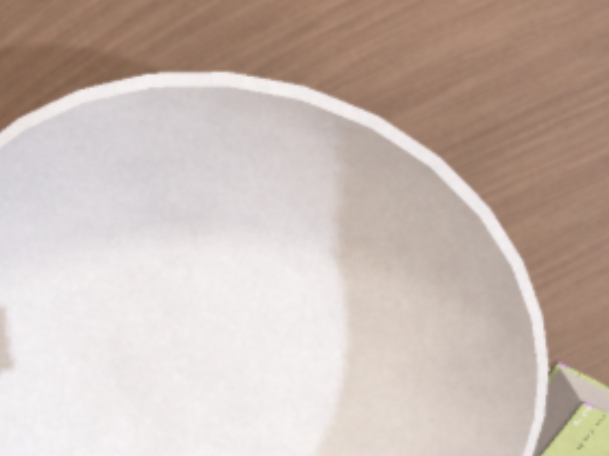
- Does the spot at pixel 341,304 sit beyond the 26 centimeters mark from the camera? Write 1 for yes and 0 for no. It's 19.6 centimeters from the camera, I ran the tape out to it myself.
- 0
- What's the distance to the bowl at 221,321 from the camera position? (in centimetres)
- 19.8 centimeters
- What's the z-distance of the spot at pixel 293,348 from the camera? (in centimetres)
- 20.2 centimeters
